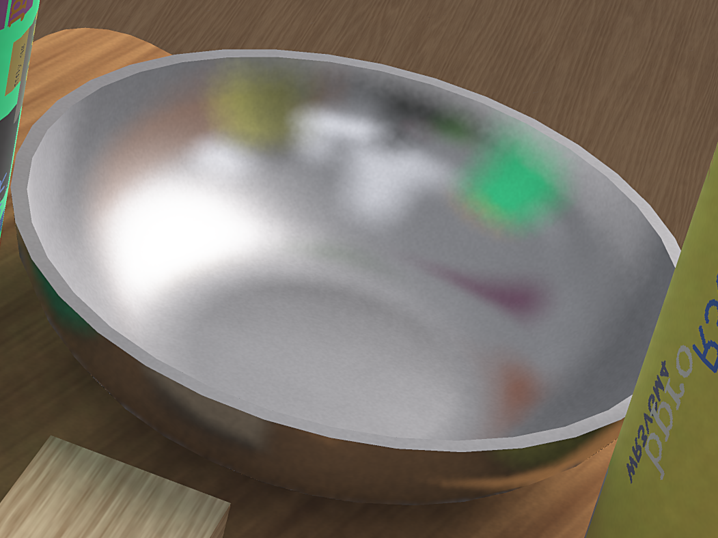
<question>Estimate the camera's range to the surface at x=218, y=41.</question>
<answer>84.3 inches.</answer>
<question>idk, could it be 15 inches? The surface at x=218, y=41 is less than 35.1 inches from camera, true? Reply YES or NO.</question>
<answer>NO.</answer>
